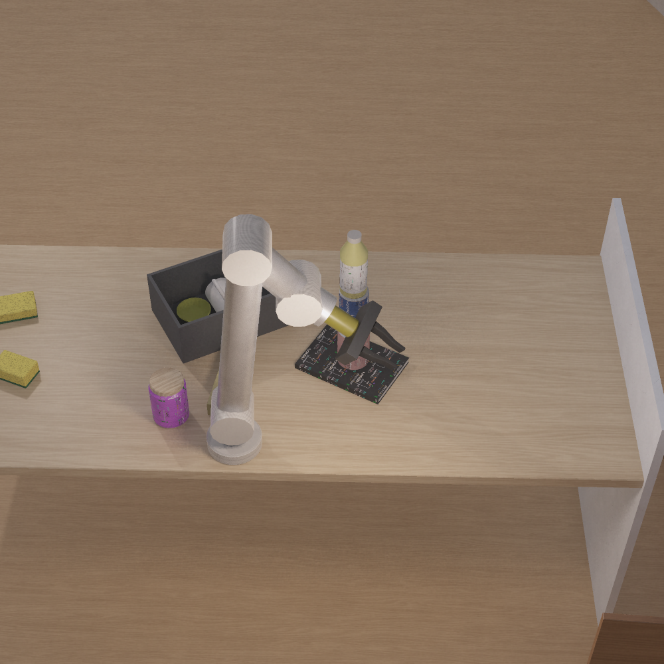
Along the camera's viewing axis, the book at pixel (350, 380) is 2.81 metres out.
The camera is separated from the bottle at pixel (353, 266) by 2.6 metres.
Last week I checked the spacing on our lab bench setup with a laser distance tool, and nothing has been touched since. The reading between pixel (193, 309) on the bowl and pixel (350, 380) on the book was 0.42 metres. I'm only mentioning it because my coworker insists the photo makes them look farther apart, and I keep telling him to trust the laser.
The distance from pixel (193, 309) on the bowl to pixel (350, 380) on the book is 0.42 metres.
